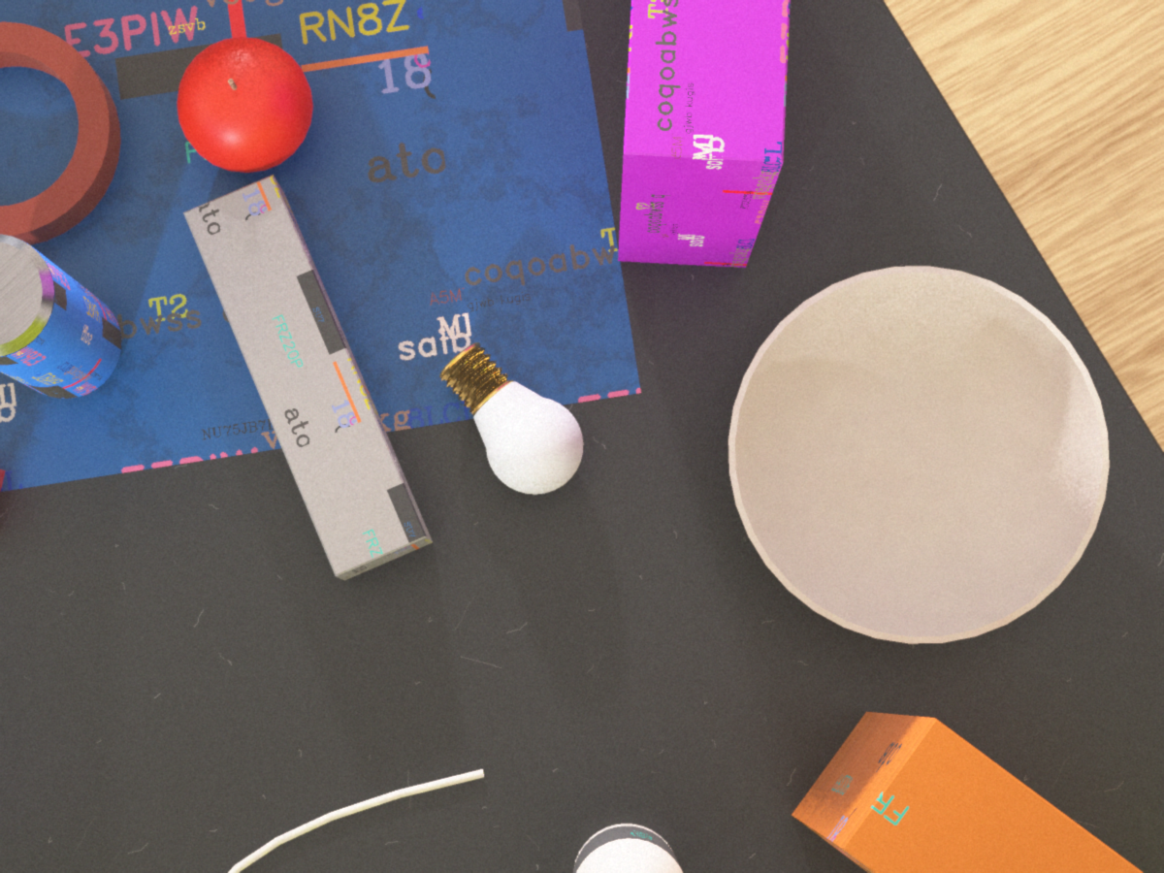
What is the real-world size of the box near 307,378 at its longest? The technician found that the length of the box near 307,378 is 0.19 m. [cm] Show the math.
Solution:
True size ≈ 19.0 cm (as stated)
No estimate is needed, so the answer is 19.0 cm.
